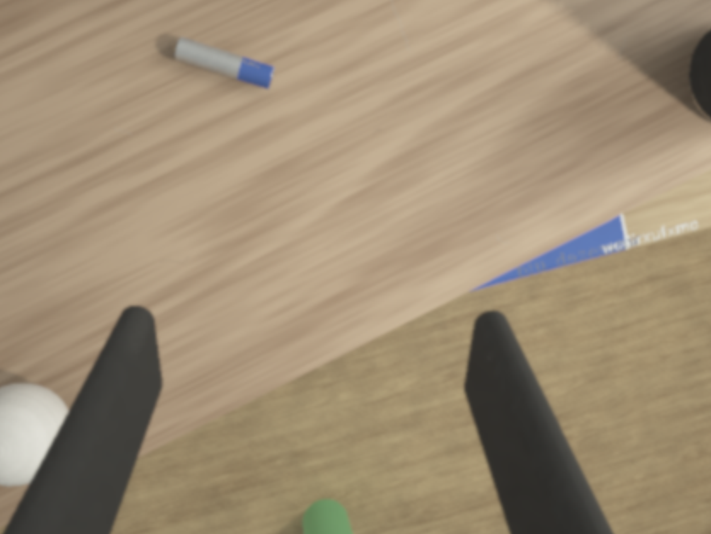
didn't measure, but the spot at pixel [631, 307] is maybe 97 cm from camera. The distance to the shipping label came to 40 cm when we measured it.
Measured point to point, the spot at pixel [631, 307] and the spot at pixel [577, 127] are 106.6 cm apart.
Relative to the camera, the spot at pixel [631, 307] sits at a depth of 126.5 cm.
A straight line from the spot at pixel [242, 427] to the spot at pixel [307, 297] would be 93.7 cm long.
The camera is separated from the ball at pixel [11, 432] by 23.9 cm.
